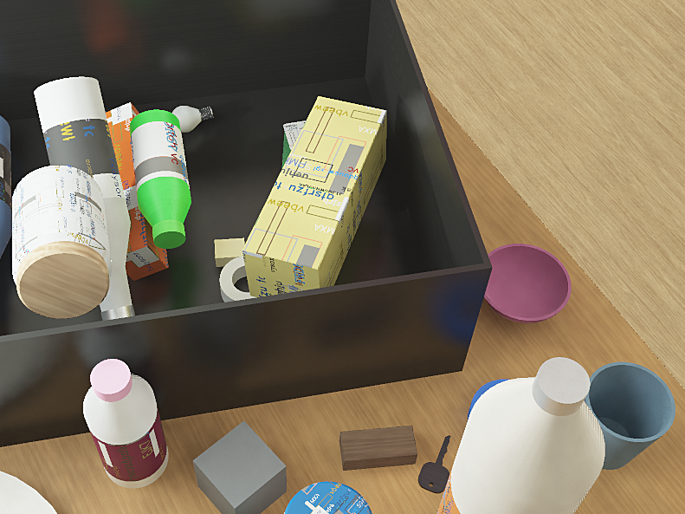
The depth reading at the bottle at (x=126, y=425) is 0.747 m.
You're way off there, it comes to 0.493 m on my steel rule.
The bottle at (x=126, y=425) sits 0.493 m from the camera.
